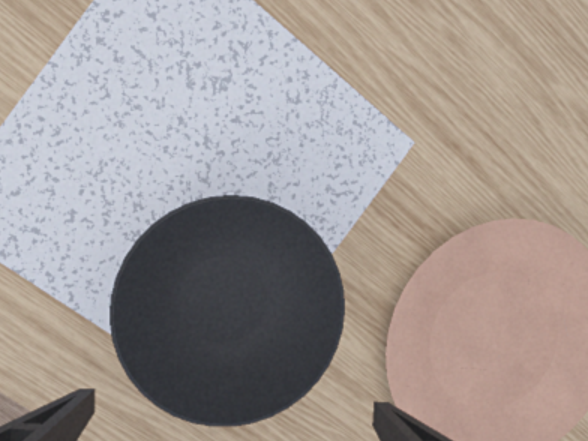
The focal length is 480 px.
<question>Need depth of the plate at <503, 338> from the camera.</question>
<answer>Looks like 47.8 cm.</answer>
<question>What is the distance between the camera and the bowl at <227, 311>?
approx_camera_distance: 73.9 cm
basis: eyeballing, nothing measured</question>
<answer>40.3 cm from the camera.</answer>
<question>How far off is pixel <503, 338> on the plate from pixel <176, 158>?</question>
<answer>Just about 35.2 cm.</answer>
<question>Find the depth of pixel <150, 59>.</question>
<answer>The depth is 38.1 cm.</answer>
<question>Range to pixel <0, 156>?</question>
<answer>Maybe 35.4 cm.</answer>
